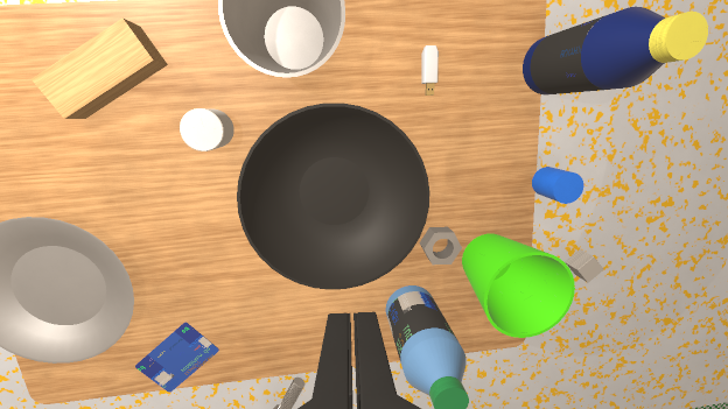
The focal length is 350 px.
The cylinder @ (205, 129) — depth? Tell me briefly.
Depth: 13in.
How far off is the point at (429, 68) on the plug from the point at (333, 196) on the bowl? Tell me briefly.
About 7in apart.
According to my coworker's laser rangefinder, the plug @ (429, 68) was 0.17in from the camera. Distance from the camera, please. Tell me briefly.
That 0.17in doesn't fit this picture. I'd estimate 14in.
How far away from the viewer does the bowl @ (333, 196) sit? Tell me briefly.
Its depth is about 15in.
